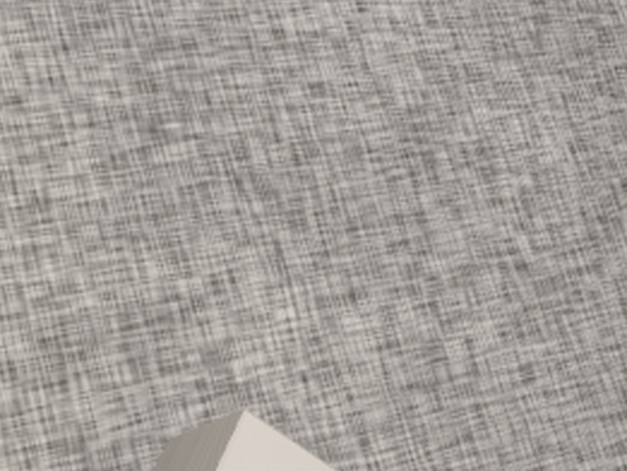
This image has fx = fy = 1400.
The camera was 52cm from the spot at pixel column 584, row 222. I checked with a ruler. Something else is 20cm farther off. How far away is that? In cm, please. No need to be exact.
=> 72
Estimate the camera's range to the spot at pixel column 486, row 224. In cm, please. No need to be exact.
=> 50
